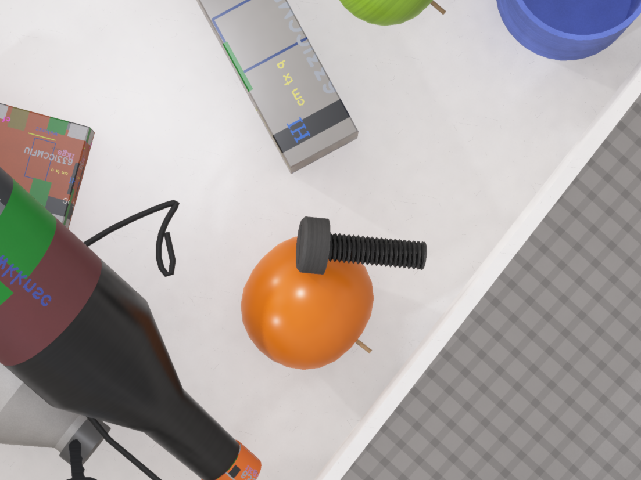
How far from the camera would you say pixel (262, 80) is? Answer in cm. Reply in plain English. The z-distance from the camera to pixel (262, 80) is 123.1 centimeters.
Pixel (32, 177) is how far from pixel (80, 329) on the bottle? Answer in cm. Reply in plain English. The distance from pixel (80, 329) on the bottle to pixel (32, 177) is 13.9 centimeters.
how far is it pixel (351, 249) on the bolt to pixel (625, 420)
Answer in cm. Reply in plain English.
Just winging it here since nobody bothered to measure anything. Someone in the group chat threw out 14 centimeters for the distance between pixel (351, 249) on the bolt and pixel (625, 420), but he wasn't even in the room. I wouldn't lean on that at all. The direct distance between pixel (351, 249) on the bolt and pixel (625, 420) works out to 20.5 centimeters.
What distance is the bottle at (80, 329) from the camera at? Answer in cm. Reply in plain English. The bottle at (80, 329) has a depth from the camera of 112.9 centimeters.
